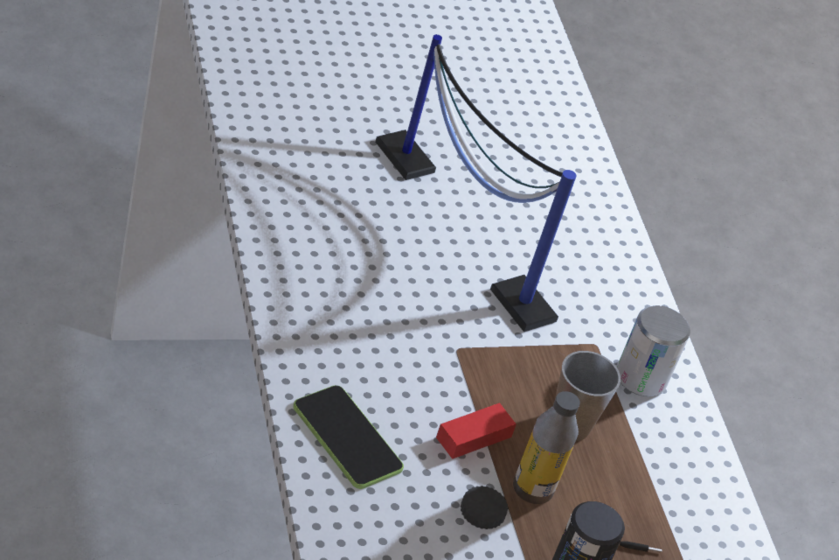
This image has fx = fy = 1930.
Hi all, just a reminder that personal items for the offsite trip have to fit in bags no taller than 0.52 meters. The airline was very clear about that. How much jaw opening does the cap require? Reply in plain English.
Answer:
Around 0.06 meters across.
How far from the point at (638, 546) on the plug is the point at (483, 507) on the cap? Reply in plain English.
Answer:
0.2 meters
